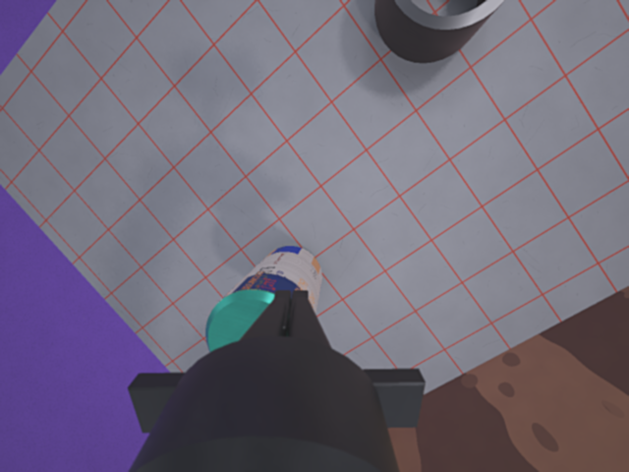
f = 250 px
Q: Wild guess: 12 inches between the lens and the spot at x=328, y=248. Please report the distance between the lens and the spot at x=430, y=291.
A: 10.1 inches
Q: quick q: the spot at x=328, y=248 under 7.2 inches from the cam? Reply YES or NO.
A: NO
